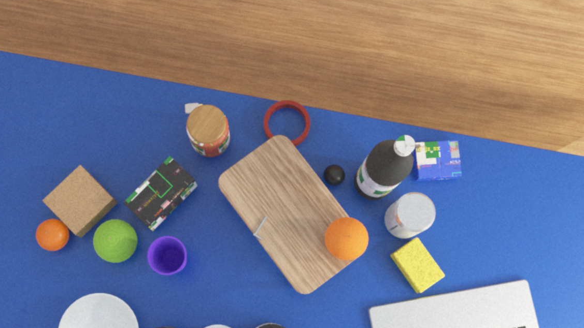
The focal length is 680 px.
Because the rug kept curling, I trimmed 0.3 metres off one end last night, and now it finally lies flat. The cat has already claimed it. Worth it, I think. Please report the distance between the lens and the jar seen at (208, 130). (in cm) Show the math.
True span ≈ 7.5 cm
Edge pixels: (189, 137), (227, 124)
Span in pixels = √((227 − 189)² + (137 − 124)²) = 40 px
Depth = focal length × true span ÷ span in pixels = 680 × 7.5 ÷ 40 = 127.5 cm
